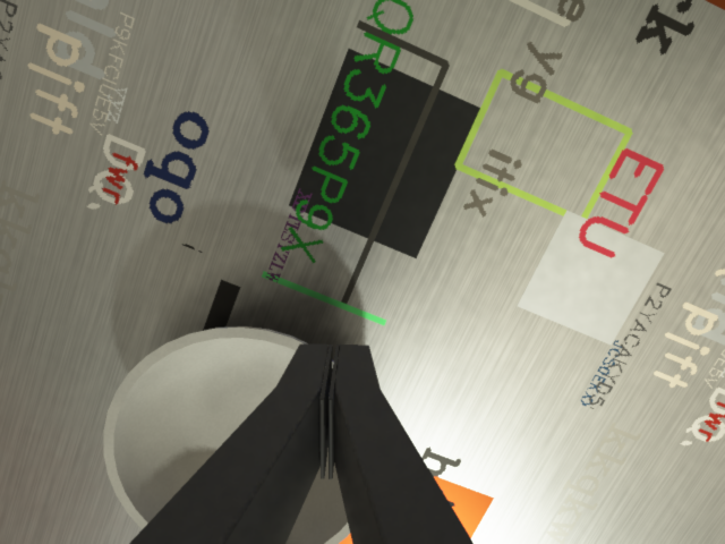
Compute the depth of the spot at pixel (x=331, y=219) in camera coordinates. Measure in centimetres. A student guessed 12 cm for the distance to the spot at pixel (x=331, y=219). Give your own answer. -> 14
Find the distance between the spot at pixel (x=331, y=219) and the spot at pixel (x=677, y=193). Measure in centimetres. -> 11
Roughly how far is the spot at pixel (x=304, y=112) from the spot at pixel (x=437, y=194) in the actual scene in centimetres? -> 5
